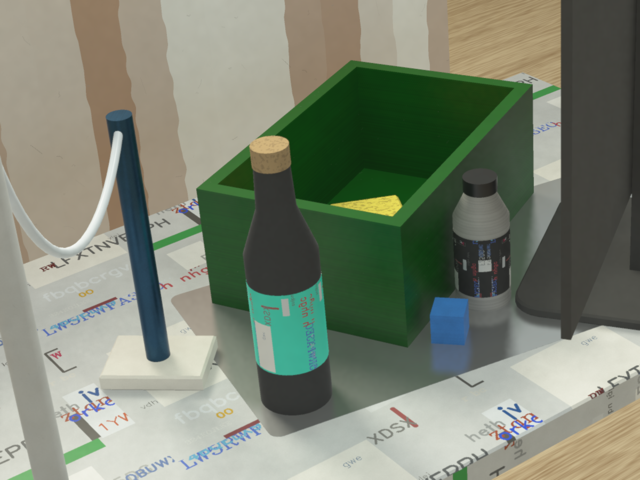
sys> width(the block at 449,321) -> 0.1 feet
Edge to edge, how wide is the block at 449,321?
0.1 feet.

